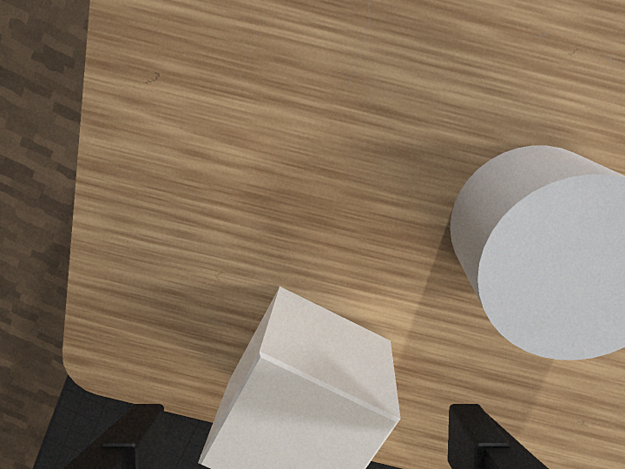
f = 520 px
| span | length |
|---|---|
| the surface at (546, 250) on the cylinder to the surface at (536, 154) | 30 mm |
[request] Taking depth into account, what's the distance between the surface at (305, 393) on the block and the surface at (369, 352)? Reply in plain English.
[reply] Straight-line distance, the surface at (305, 393) on the block to the surface at (369, 352): 30 mm.
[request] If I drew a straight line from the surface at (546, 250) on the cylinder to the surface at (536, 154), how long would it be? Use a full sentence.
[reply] The straight-line distance between the surface at (546, 250) on the cylinder and the surface at (536, 154) is 30 mm.
